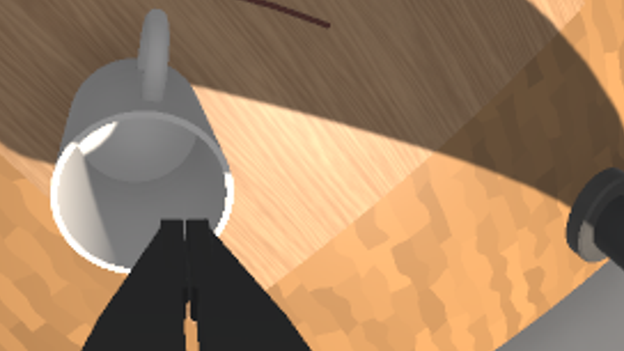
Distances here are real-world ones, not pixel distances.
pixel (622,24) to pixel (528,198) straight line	171 mm.
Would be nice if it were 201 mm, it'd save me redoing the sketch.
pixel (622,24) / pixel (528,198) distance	171 mm.
